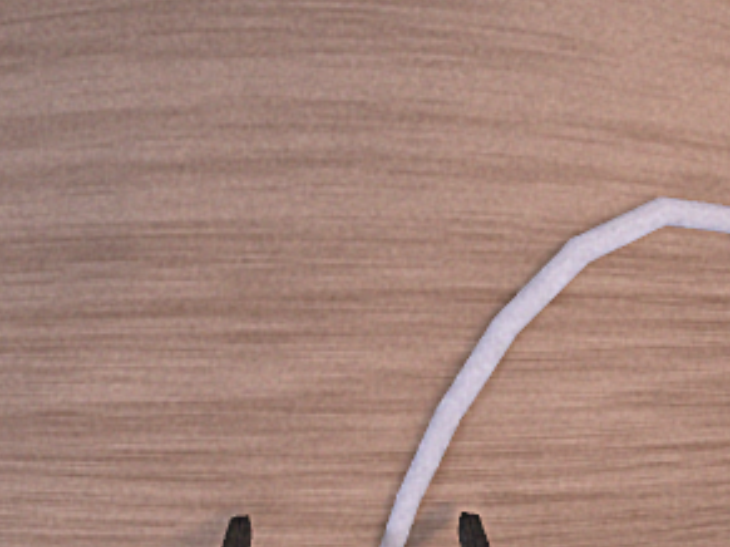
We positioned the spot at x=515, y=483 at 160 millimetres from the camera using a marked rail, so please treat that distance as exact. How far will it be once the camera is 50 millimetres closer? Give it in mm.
That would be 110 millimetres.
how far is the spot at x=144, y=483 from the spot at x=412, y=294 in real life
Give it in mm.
Straight line: 81 millimetres.
